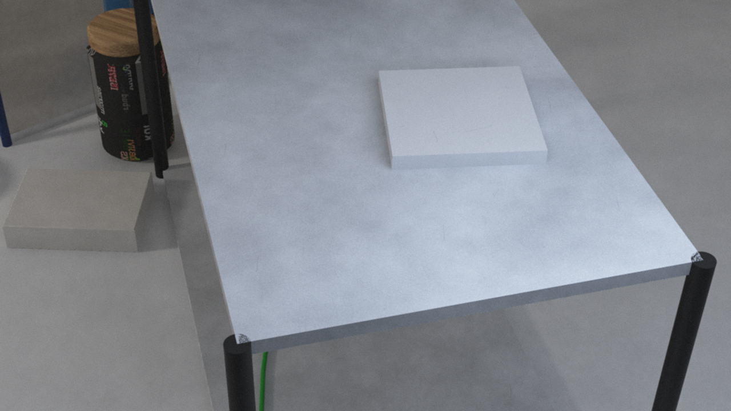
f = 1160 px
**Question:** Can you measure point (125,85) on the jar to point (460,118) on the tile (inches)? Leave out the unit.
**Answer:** 17.5

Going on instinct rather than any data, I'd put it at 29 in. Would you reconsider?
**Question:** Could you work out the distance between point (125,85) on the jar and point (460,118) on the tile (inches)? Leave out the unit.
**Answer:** 17.5

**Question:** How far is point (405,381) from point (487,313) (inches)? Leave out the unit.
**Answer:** 3.9

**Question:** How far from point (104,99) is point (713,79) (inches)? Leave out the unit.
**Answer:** 24.3

